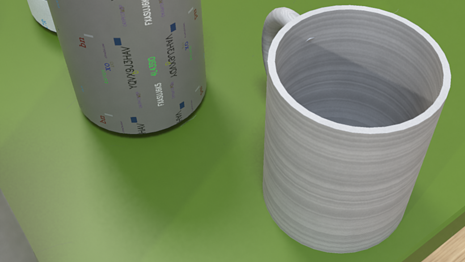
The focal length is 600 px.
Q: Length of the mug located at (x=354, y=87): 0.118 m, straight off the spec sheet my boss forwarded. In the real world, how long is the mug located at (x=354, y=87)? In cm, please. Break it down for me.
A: Physical size = 11.8 cm (from the question)
There's nothing to calculate: the length is 11.8 cm.
